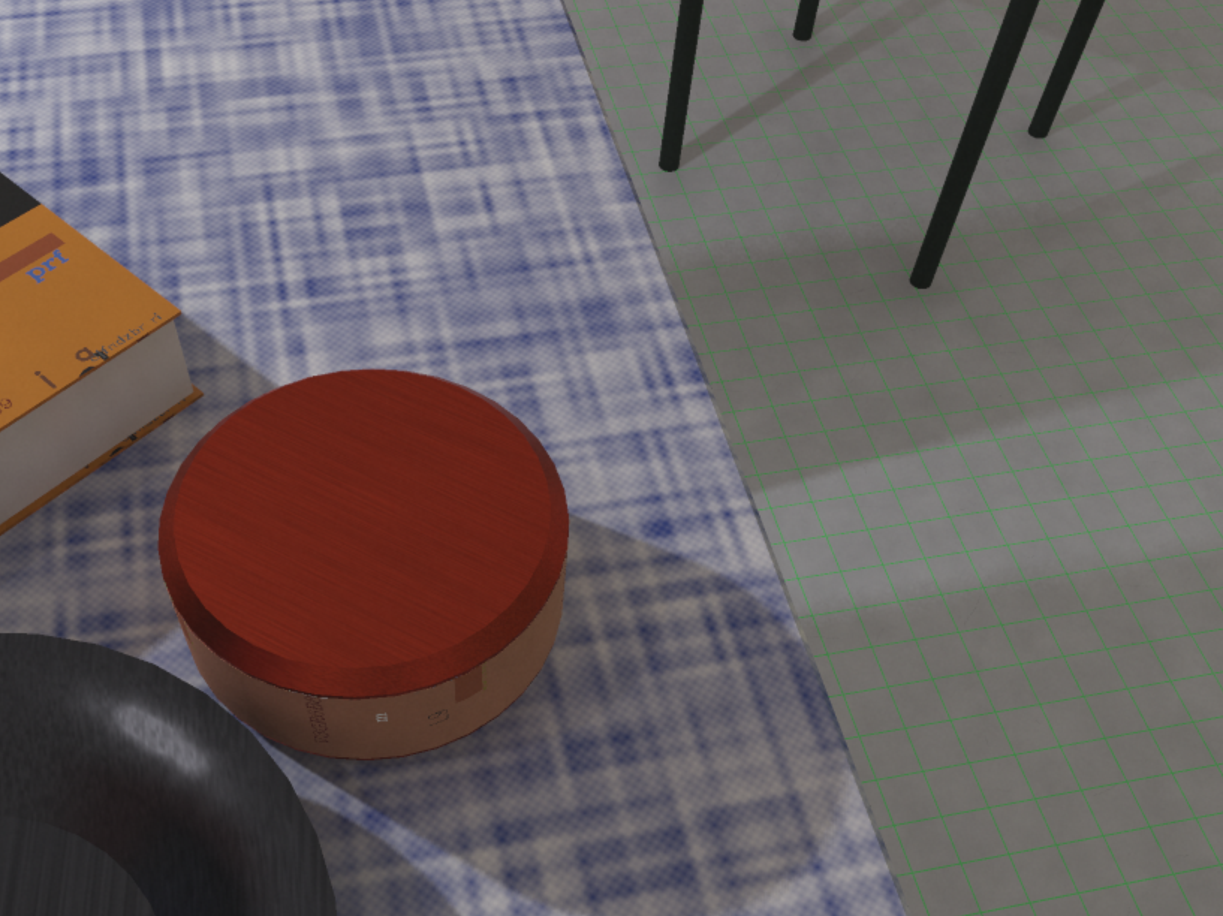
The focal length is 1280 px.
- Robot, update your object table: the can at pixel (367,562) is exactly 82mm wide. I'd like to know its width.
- 82mm.
